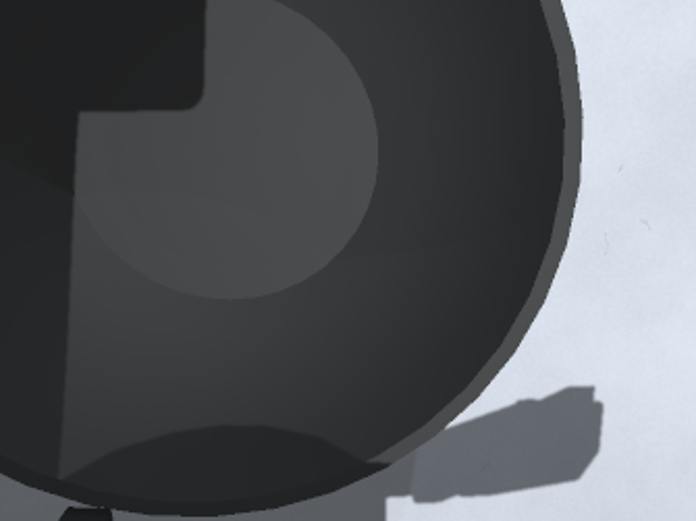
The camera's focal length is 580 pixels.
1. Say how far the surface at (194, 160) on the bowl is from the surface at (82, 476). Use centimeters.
6
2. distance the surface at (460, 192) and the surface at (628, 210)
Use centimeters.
5
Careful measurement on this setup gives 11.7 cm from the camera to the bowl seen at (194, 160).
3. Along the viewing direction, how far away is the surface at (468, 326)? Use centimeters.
10.4
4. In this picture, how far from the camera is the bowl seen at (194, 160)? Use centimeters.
11.7
